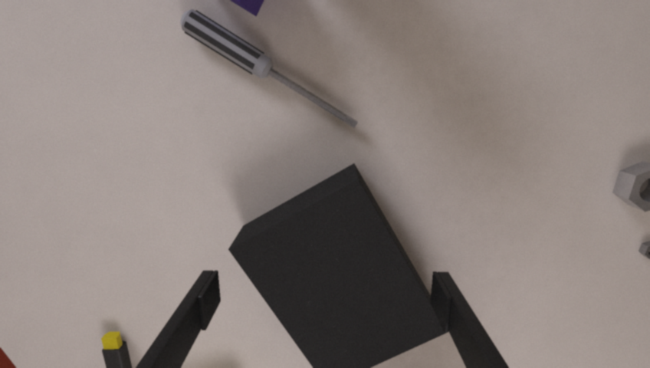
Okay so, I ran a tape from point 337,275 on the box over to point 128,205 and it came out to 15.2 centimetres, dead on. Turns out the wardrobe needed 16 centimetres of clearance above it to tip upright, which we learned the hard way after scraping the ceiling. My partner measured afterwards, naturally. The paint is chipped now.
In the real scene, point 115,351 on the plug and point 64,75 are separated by 19.7 centimetres, point to point.
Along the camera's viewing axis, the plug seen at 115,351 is 26.7 centimetres out.
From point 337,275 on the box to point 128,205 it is 15.2 centimetres.
